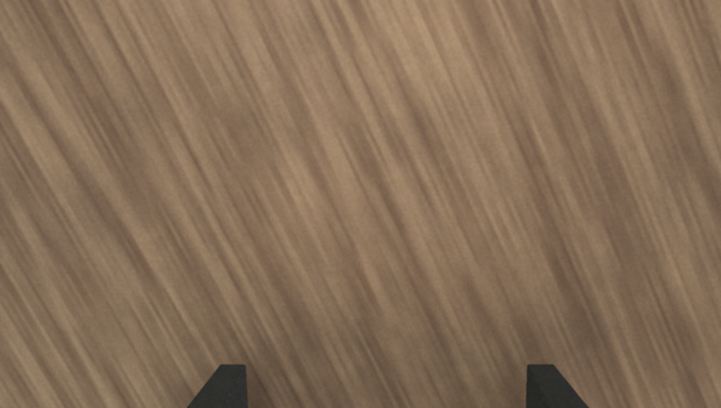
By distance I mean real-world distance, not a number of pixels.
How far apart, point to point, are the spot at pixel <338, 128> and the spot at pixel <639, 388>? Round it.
about 10 cm
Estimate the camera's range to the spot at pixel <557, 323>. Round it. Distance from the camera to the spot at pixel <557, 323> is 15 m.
About 15 cm, going by the photo. Is 15 m a typo?
